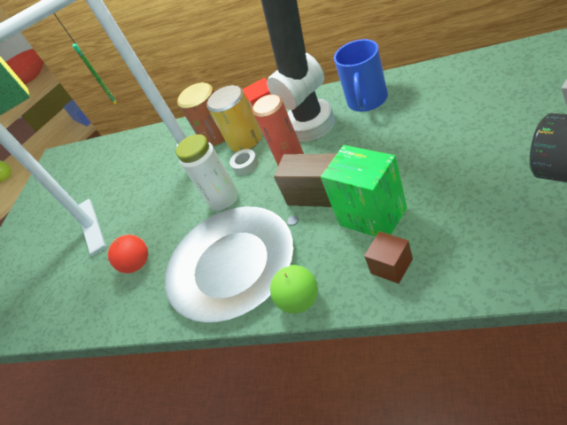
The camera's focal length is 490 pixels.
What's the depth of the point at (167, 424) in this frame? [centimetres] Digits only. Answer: 155
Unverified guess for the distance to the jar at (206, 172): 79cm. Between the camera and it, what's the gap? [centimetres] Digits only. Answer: 81
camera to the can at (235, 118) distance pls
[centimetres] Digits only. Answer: 91
